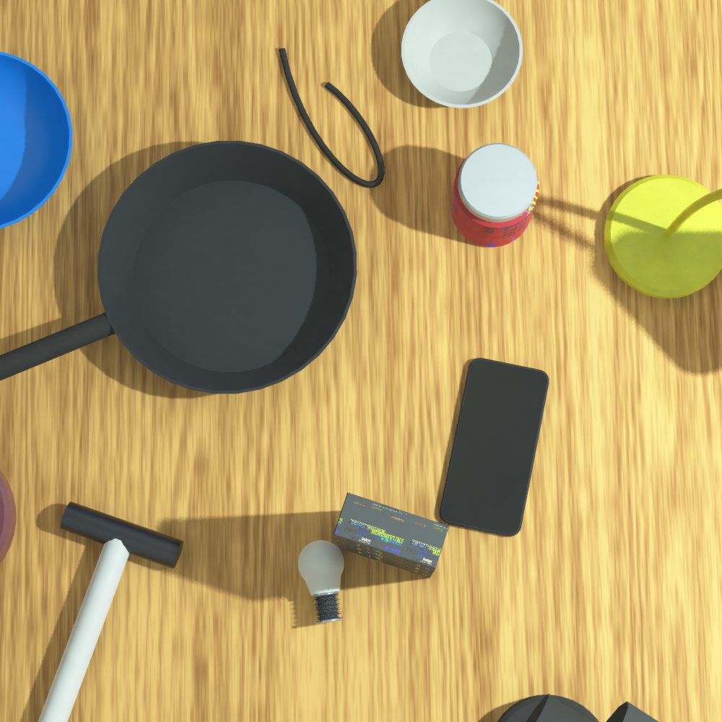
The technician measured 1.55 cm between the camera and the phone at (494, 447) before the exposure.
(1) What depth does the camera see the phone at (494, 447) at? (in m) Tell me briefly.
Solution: That 1.55 cm doesn't fit this picture. I'd estimate 1.55 metres.
